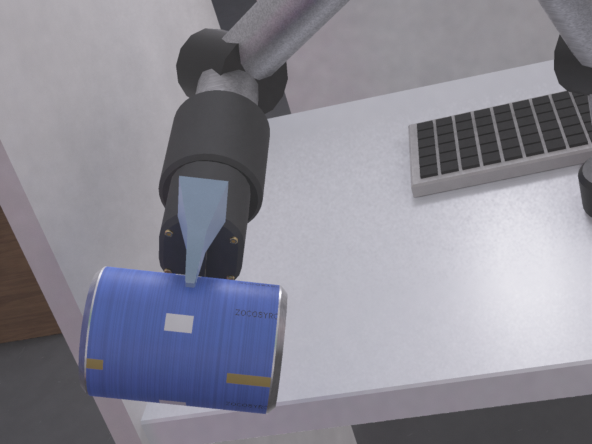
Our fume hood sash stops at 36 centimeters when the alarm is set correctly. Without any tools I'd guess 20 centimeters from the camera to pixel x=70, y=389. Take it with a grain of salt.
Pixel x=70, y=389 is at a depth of 201.9 centimeters.
